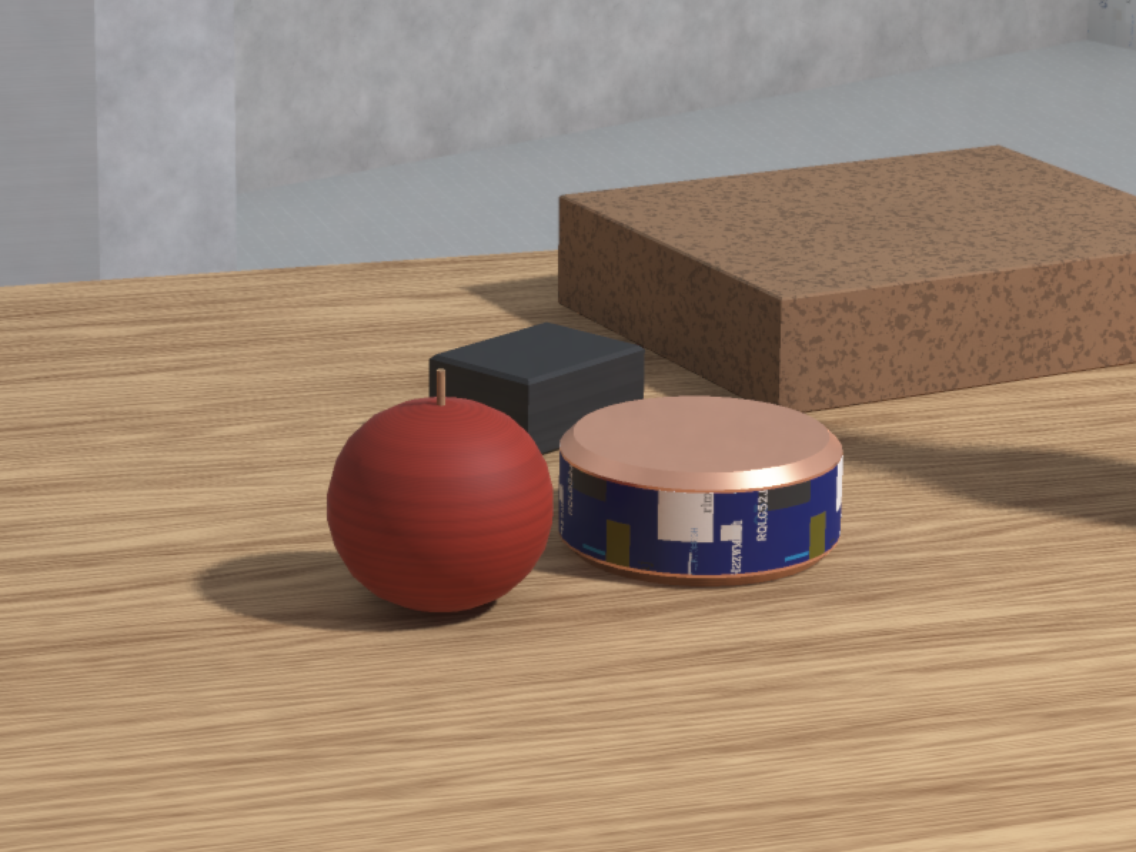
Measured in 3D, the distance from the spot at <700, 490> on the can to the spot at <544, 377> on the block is 136 millimetres.
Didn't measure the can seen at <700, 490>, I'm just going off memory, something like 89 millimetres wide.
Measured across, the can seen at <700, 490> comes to 83 millimetres.
